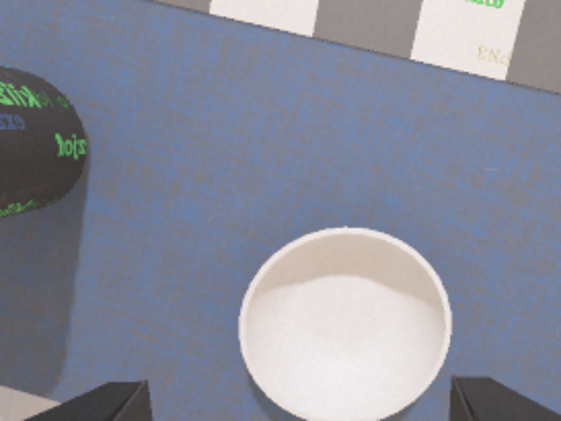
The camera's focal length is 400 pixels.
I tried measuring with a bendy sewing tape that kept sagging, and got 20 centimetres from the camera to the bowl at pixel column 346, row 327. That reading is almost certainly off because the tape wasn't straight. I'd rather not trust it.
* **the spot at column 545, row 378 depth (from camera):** 23.2 centimetres.
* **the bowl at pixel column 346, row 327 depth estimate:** 23.8 centimetres.
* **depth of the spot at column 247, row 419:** 26.2 centimetres.
